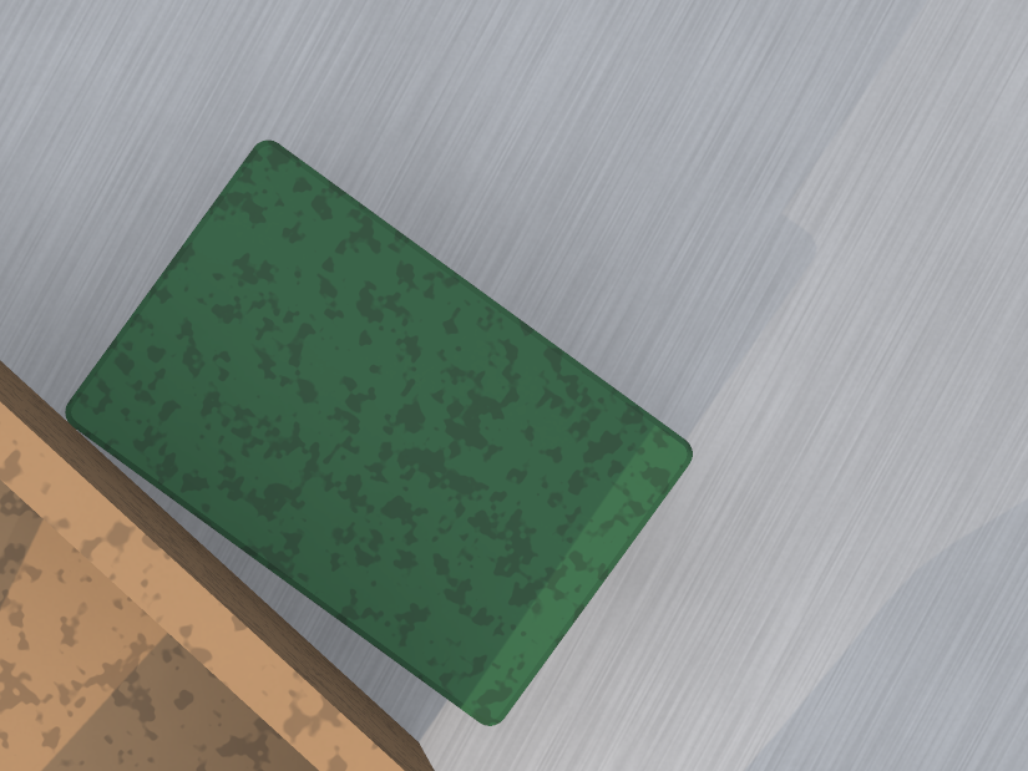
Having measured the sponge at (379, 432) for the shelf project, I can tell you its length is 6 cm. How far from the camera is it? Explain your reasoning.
Real size ~ 6.0 cm (given)
Edges: (161, 274), (596, 591)
Size in pixels = sqrt((596 - 161)**2 + (591 - 274)**2) = 538 px
Focal length ~ 4240 px
Depth = focal length * real size / size in pixels = 4240 * 6.0 / 538 = 47.3 cm
